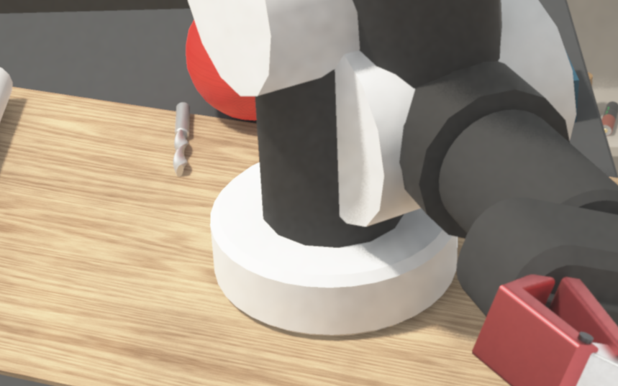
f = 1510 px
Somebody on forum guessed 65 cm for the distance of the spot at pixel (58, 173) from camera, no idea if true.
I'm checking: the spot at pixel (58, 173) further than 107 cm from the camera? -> no
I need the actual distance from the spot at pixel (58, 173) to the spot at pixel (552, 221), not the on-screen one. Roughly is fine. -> 38 cm
